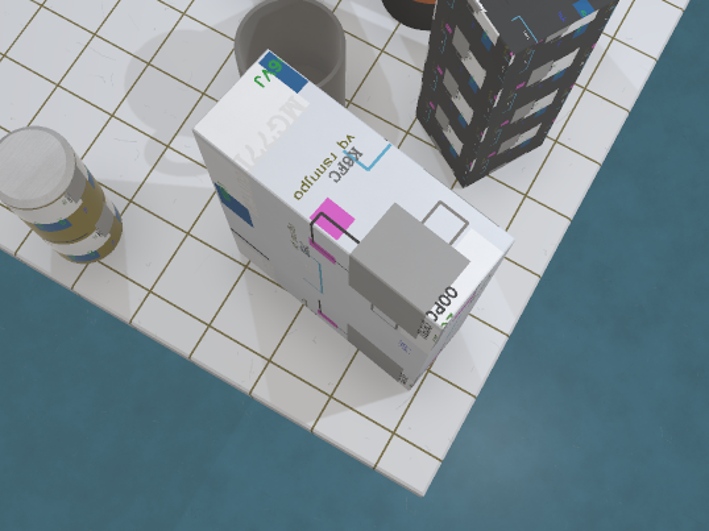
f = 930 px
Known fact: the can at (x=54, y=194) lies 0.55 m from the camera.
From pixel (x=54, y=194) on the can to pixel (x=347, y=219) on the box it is 0.202 m.
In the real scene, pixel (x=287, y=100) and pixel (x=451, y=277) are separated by 0.121 m, point to point.
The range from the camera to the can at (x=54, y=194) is 0.55 m.
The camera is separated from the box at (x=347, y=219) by 0.45 m.
